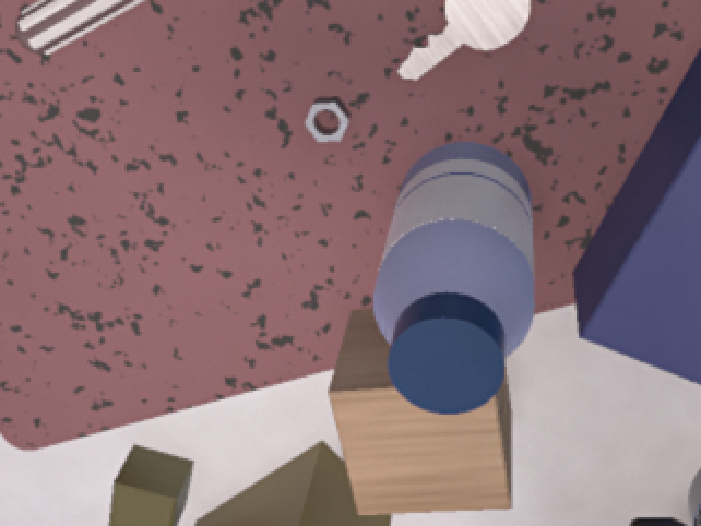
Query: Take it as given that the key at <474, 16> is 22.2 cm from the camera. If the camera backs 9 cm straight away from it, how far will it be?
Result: 31.2 cm
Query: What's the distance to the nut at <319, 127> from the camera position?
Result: 24.1 cm
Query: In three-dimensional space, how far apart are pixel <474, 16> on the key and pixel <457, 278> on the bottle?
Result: 6.9 cm
